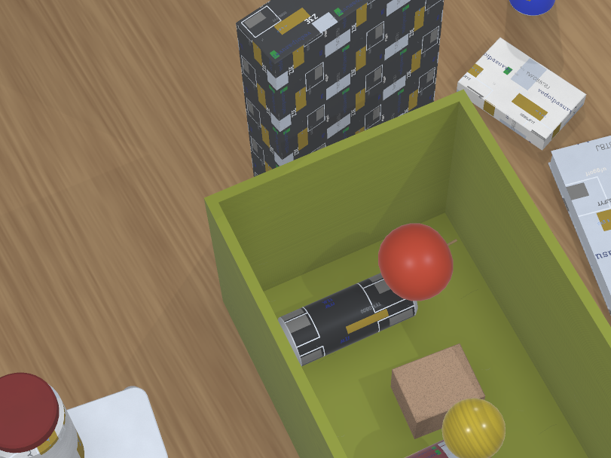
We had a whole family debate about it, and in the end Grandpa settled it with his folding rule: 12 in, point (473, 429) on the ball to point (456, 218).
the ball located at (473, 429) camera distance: 52.9 in
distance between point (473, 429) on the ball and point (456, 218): 12 in
